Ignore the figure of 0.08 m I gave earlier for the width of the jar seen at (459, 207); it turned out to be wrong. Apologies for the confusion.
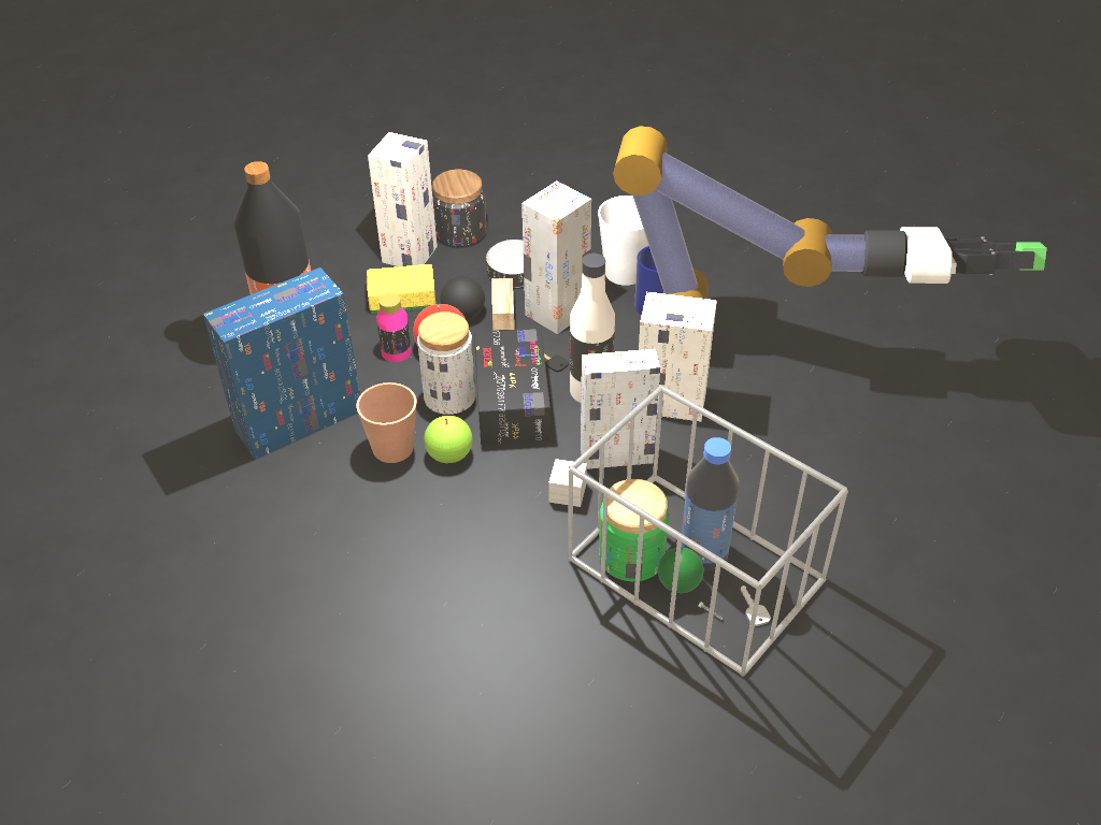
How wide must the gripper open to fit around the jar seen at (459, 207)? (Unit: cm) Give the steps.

Depth ≈ 189.7 cm
Edge pixels: (433, 209), (483, 206)
Span in pixels = √((483 - 433)² + (209 - 206)²) = 50 px
Focal length ≈ 1210 px
True span = depth × span in pixels / focal length = 189.7 × 50 / 1210 = 7.8 cm
